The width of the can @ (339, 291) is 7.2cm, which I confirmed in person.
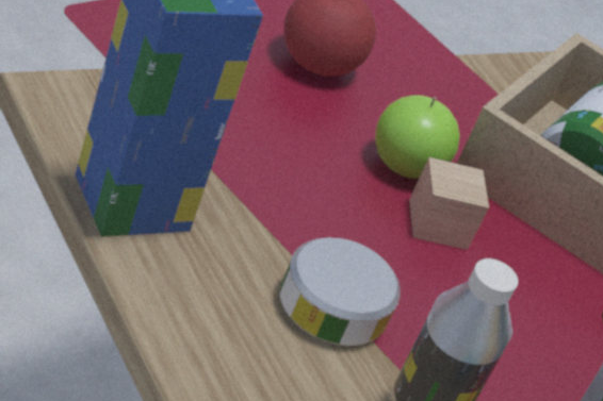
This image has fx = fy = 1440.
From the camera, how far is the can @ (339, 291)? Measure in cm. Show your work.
Physical size ≈ 7.2 cm (given)
Endpoints: (287, 270), (392, 312)
Size in pixels = sqrt((392 - 287)^2 + (312 - 270)^2) = 113 px
Distance = focal length * physical size / size in pixels = 1440 * 7.2 / 113 = 91.8 cm
